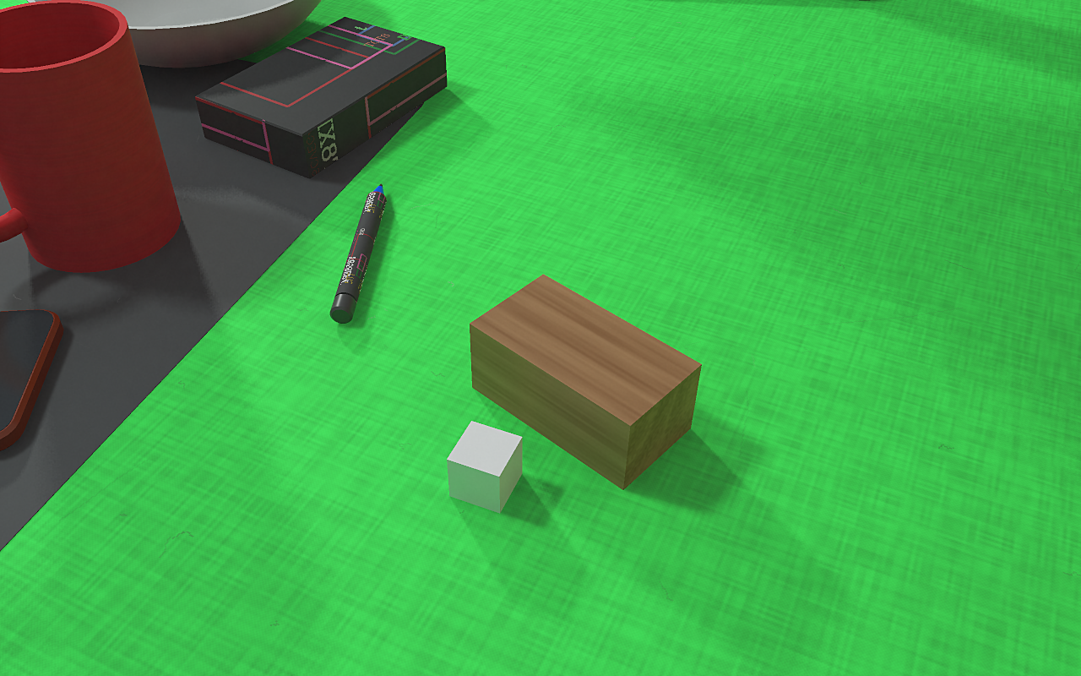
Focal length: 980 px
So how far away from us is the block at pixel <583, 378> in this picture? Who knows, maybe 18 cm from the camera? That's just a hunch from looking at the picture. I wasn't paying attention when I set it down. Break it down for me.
Physical size ≈ 5.1 cm
Opposite edges: (540, 434), (619, 318)
Apparent size = sqrt((619 - 540)^2 + (434 - 318)^2) = 140 px
Depth = focal length * physical size / apparent size = 980 * 5.1 / 140 = 35.7 cm
